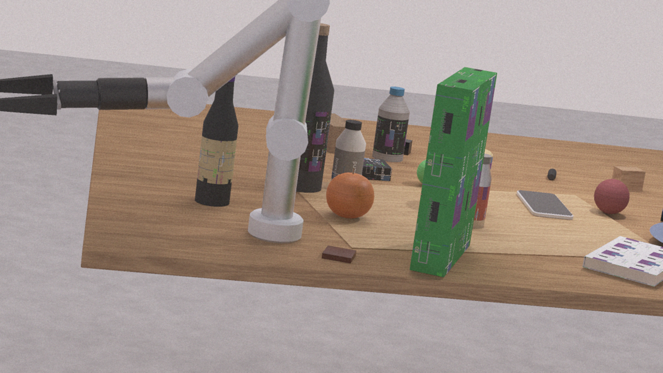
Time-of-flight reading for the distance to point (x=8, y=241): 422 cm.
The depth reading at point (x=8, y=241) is 422 cm.
